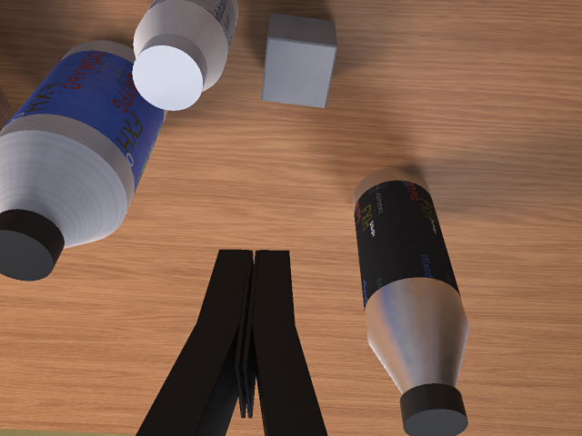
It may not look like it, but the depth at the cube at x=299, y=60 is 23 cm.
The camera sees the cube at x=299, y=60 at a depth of 23 cm.
